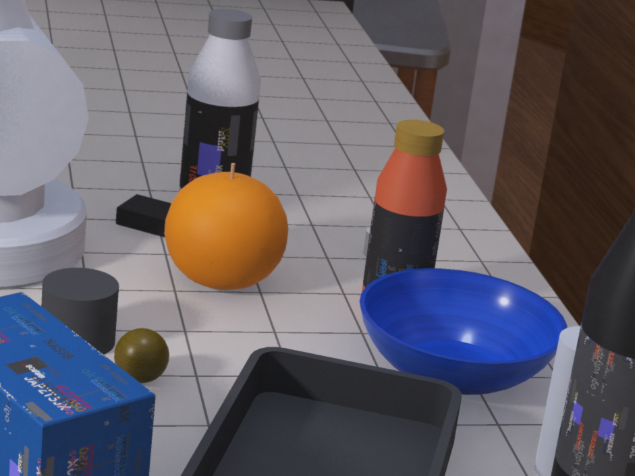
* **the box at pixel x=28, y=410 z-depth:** 28.8 inches
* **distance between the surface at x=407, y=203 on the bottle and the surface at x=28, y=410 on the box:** 13.5 inches
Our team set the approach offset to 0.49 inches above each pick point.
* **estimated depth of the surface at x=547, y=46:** 155 inches
